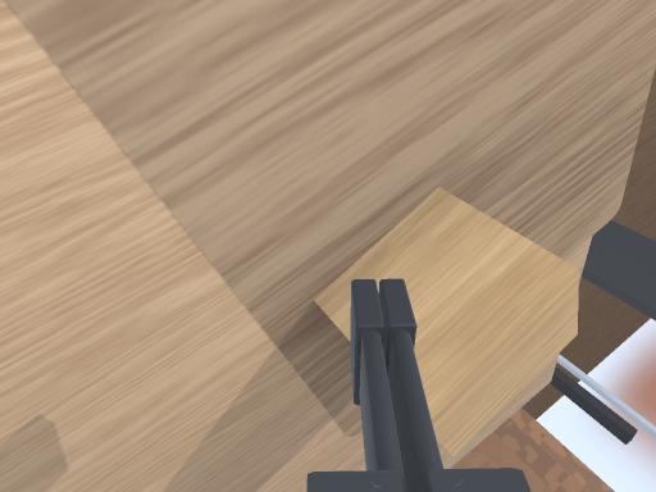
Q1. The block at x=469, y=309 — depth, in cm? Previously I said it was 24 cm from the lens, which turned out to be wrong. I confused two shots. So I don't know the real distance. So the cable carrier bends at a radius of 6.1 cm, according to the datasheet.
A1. 18.2

